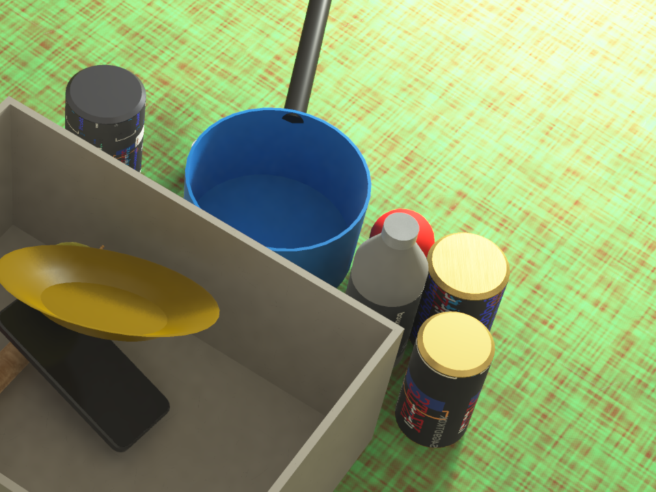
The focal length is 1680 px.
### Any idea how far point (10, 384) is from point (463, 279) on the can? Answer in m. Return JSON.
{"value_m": 0.4}

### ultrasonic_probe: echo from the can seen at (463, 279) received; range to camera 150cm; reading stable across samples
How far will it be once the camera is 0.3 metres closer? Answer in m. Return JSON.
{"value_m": 1.2}

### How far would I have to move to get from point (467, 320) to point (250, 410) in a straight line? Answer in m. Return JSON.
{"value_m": 0.22}

